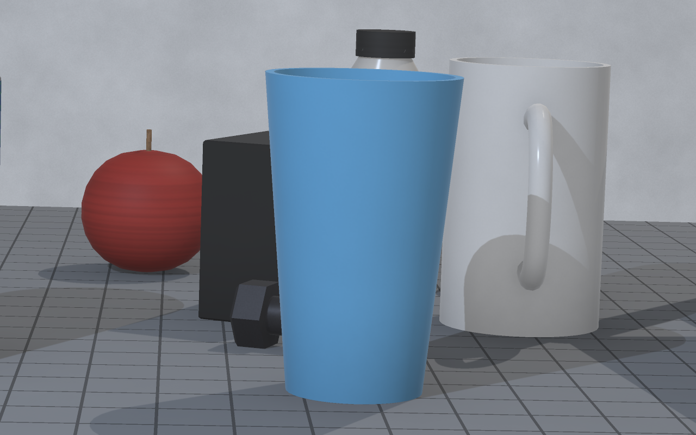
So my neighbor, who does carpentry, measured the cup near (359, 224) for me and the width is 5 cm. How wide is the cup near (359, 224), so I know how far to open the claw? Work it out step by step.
True size ~ 5.0 cm (given)
So the width is 5.0 cm.
